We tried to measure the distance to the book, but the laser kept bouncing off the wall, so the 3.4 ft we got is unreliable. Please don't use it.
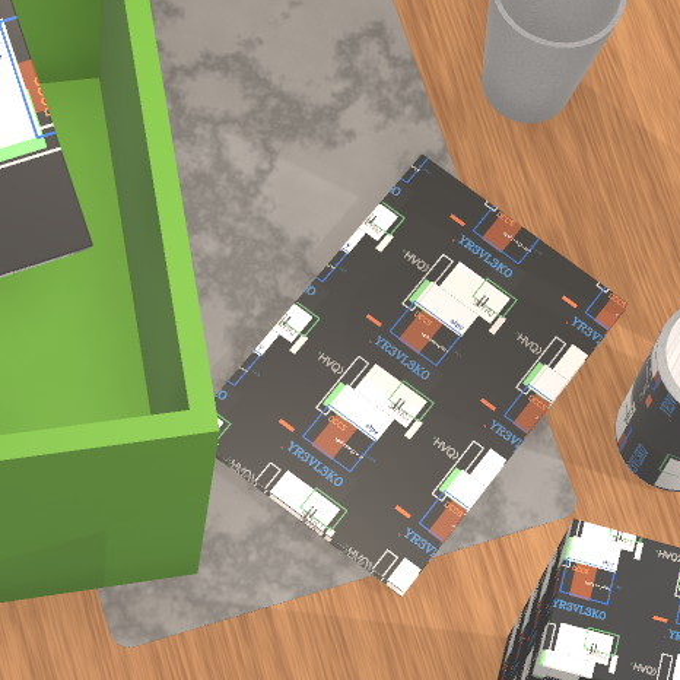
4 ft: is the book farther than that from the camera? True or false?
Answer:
True
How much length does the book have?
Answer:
0.7 ft
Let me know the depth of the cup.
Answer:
4.9 ft
